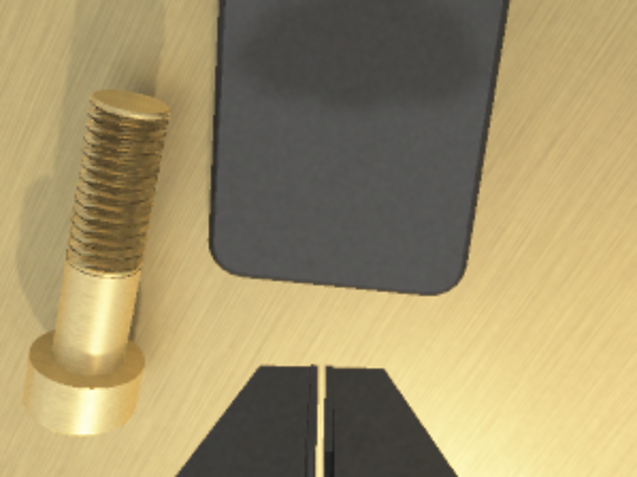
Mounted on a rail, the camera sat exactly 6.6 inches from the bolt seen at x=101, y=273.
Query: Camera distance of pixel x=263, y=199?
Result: That's 6.8 inches.
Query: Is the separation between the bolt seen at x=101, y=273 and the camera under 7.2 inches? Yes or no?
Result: yes
